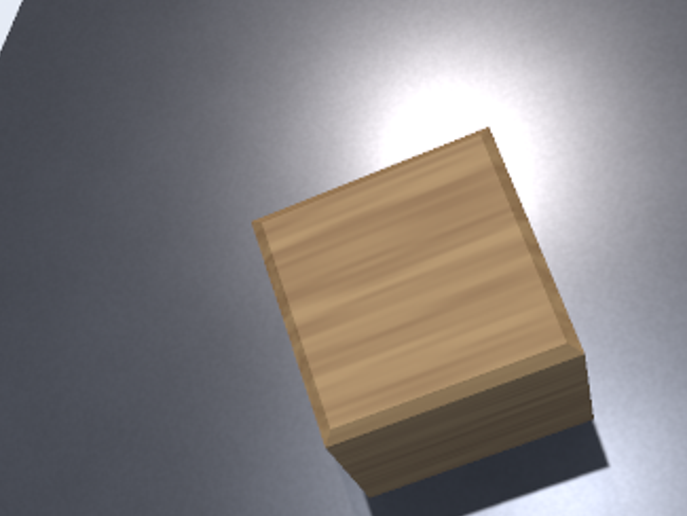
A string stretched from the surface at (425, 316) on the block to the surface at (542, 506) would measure 1.4 in.
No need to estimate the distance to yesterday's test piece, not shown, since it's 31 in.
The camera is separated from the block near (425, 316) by 6.3 in.
